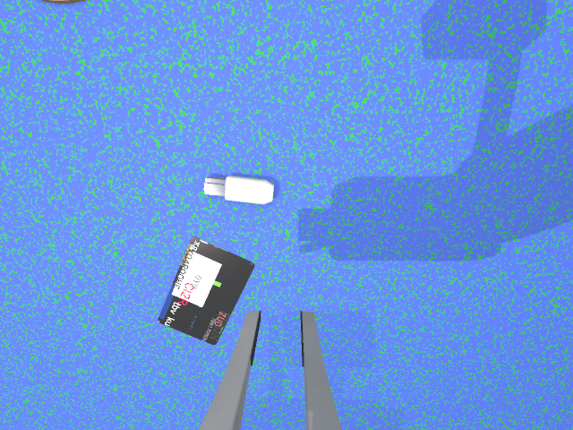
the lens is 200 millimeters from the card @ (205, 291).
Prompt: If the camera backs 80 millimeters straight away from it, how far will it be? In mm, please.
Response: 280 millimeters.

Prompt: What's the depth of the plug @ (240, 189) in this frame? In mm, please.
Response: 170 millimeters.

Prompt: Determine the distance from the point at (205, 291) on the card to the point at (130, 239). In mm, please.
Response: 64 millimeters.

